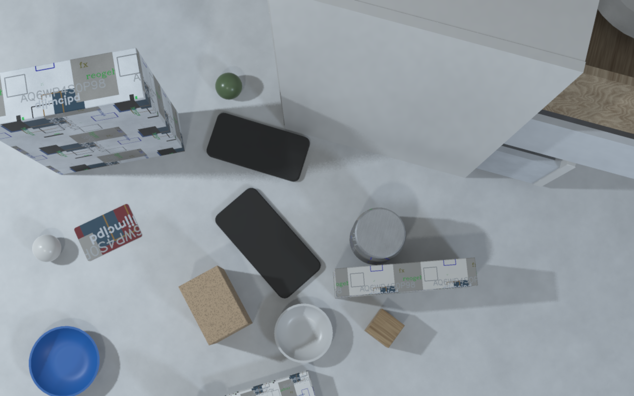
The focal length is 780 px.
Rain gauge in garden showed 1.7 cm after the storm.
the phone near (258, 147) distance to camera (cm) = 115.1
